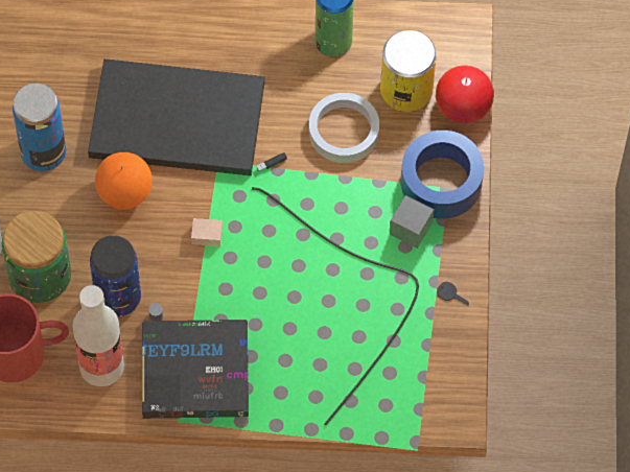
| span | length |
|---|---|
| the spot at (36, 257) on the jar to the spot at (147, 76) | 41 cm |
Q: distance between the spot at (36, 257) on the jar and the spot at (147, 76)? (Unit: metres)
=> Straight line: 0.41 meters.
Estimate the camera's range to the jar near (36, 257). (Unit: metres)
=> Depth: 4.38 meters.
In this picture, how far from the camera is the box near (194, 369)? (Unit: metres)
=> The camera is 4.42 meters from the box near (194, 369).
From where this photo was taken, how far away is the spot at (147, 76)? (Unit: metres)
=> The depth is 4.64 meters.
